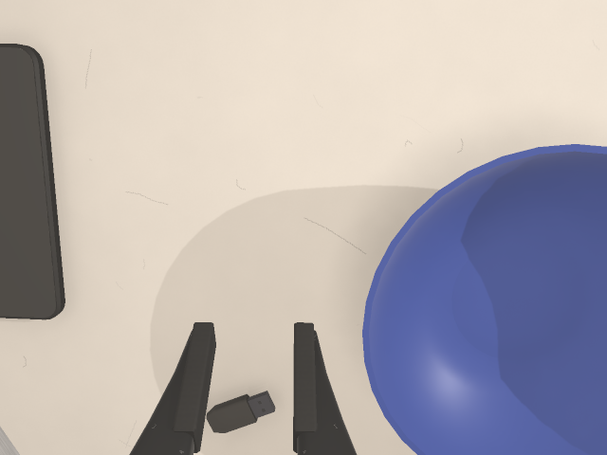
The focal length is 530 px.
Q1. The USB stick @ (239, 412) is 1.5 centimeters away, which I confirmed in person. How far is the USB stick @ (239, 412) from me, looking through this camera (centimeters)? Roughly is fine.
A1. I think there's been a mix-up: it looks like 30 centimeters, not 1.5 centimeters.

